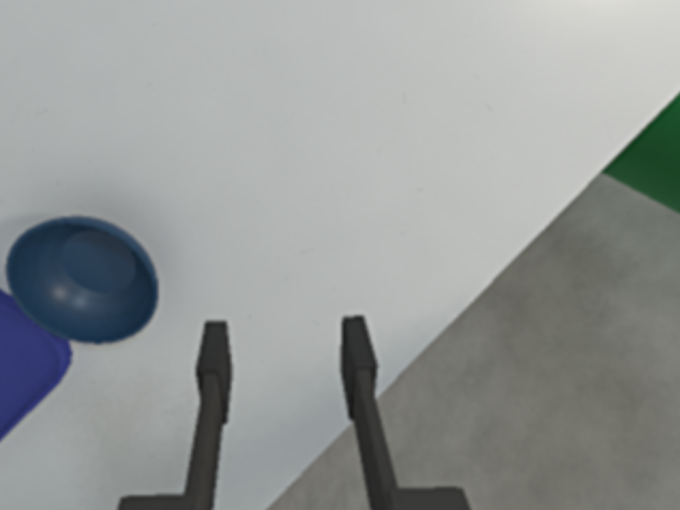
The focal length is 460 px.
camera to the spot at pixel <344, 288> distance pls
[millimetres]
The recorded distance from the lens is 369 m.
That 369 m doesn't fit this picture. I'd estimate 369 millimeters.
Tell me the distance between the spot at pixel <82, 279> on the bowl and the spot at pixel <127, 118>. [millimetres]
132 millimeters
